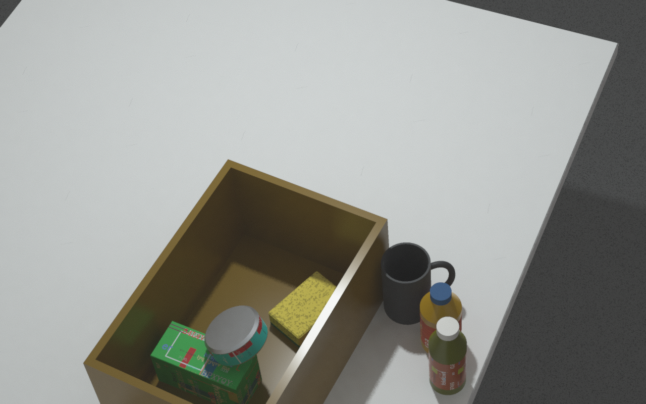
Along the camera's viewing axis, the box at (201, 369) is 1.8 meters out.
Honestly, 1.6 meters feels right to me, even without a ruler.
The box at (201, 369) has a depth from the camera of 1.8 meters.
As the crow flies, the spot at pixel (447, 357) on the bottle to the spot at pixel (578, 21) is 1.6 meters.
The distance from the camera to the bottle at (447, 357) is 1.8 meters.
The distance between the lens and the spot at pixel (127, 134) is 2.2 meters.
